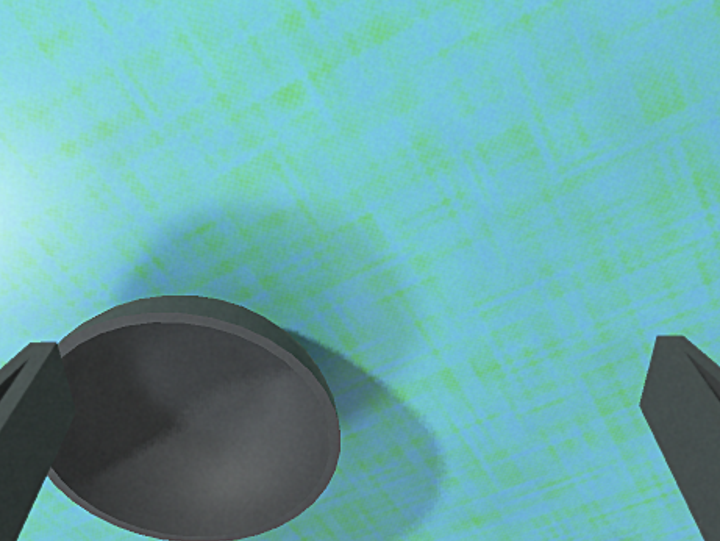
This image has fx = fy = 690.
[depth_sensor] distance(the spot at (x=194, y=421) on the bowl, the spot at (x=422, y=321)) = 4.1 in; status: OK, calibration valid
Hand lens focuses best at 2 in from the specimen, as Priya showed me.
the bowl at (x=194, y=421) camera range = 11.4 in.
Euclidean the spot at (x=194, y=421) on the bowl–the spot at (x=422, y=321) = 4.1 in.
